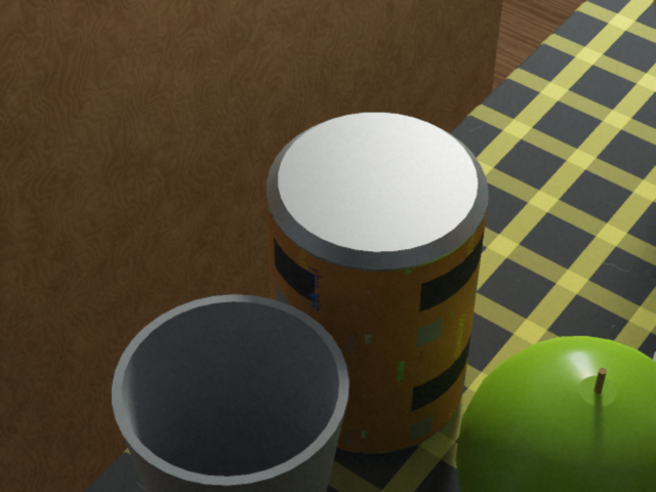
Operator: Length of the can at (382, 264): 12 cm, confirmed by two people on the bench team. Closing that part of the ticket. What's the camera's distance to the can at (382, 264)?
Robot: 39.3 cm
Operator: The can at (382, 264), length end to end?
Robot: 12 cm
